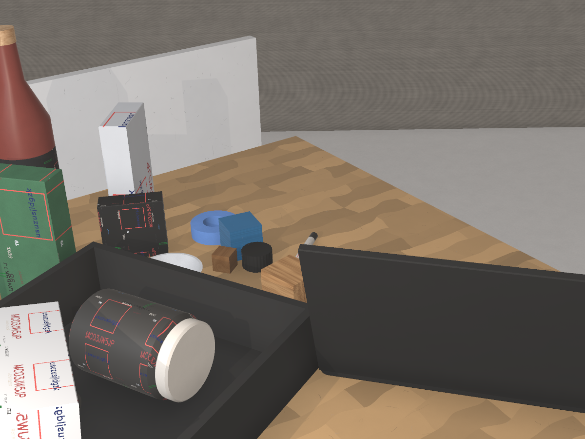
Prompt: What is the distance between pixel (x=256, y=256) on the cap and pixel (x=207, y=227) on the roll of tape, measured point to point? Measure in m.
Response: Somewhere around 0.113 m.

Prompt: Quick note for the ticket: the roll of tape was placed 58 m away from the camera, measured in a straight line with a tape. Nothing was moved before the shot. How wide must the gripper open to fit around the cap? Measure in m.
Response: It measures about 0.038 m.

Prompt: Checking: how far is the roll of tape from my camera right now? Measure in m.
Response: I think there's been a mix-up: it looks like 1.114 m, not 58 m.

